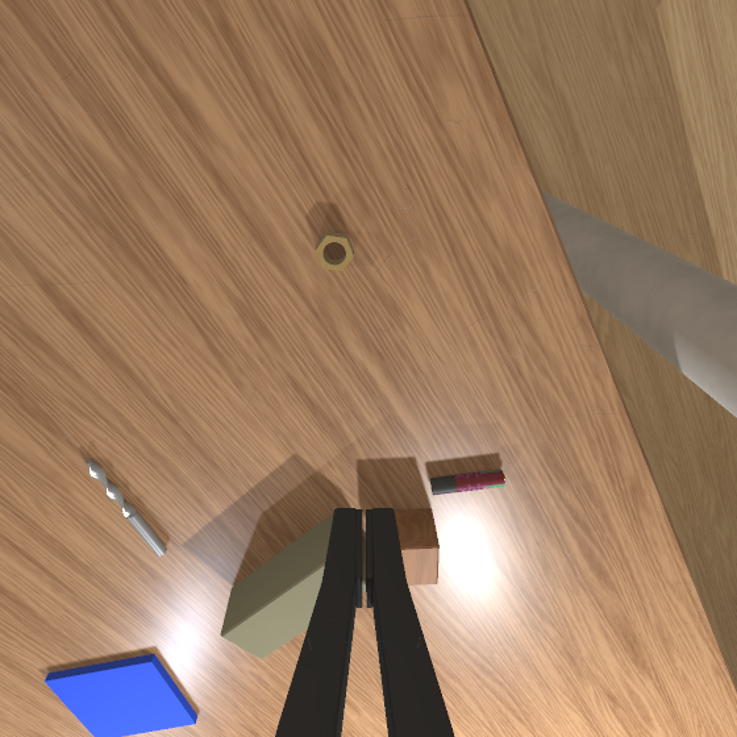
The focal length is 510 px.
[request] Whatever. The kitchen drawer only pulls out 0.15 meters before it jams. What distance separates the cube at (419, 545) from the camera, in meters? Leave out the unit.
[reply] 0.301
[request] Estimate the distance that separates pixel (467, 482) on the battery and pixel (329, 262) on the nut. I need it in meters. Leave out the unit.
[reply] 0.156
